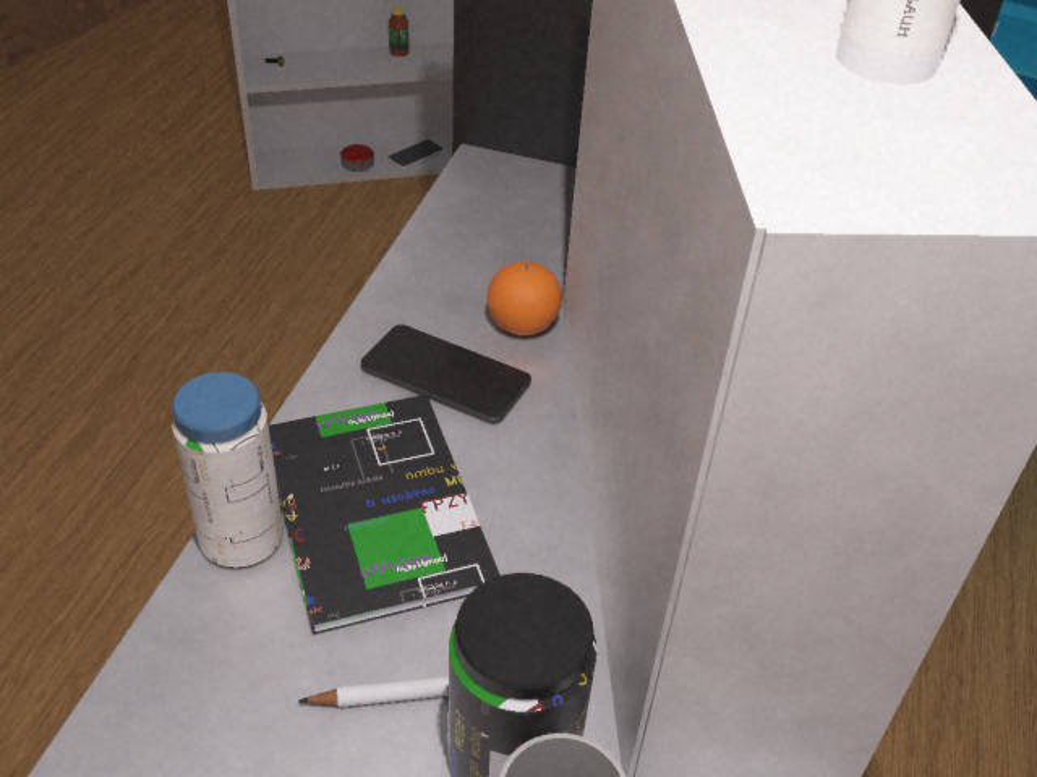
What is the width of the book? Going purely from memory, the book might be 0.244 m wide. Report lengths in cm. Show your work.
Distance ~ 89.8 cm
Opposite edges: (287, 531), (464, 486)
Span in pixels = sqrt((464 - 287)**2 + (531 - 486)**2) = 183 px
Focal length ~ 1110 px
Physical span = distance * span in pixels / focal length = 89.8 * 183 / 1110 = 14.8 cm
